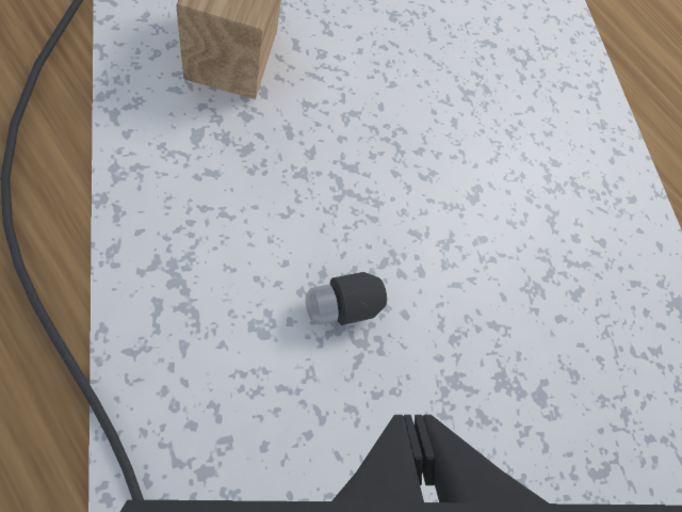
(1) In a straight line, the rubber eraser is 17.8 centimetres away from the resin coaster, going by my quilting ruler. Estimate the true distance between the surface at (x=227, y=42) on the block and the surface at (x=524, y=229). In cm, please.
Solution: 19.1
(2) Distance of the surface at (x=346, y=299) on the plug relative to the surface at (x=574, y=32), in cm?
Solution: 27.8
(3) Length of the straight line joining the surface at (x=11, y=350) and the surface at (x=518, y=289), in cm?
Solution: 24.8
